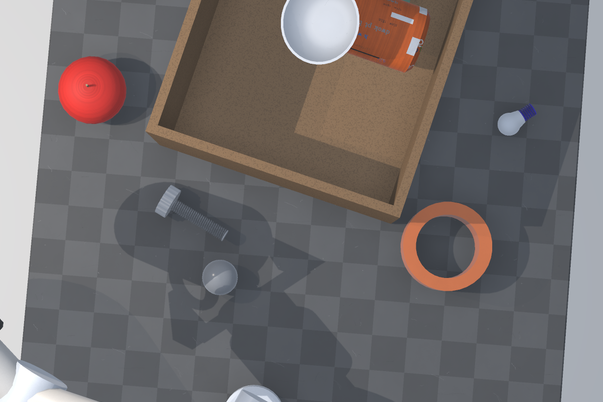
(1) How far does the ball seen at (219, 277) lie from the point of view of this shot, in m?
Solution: 1.8 m
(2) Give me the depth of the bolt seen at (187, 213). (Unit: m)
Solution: 1.8 m
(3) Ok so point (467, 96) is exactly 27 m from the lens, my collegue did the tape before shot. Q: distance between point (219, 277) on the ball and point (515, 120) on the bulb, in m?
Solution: 0.4 m
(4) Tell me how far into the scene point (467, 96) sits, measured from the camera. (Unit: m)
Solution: That 27 m doesn't fit this picture. I'd estimate 1.9 m.
